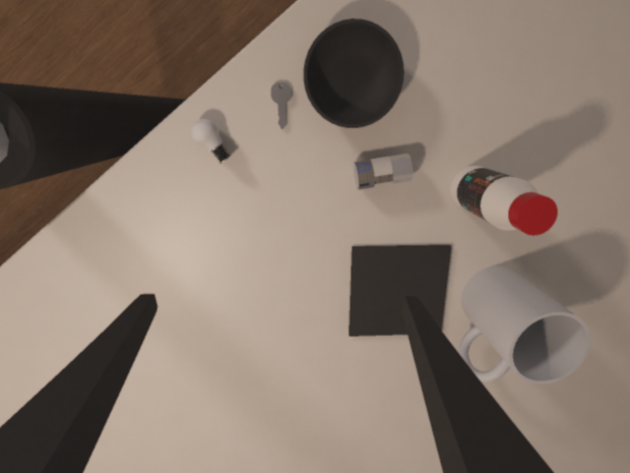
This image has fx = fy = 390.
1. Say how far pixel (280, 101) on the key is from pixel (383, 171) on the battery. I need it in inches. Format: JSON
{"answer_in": 4.3}
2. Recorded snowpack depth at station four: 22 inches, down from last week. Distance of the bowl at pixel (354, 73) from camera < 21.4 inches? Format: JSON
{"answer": true}
